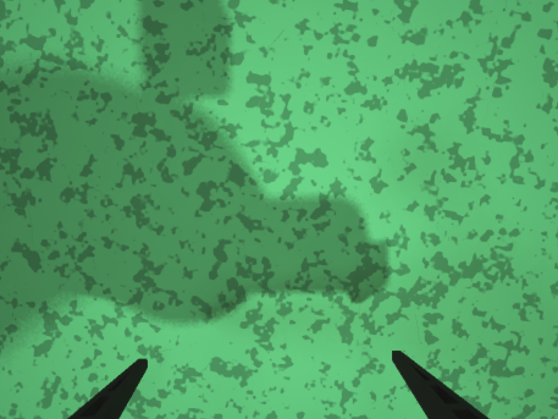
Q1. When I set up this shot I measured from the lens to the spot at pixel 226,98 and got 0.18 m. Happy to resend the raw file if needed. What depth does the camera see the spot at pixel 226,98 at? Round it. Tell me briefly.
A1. That's given as 0.18 m.

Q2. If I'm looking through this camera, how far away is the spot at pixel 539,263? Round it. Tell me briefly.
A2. Depth: 0.19 m.

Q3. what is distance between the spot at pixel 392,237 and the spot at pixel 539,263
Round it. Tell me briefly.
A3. It comes to 0.09 m.

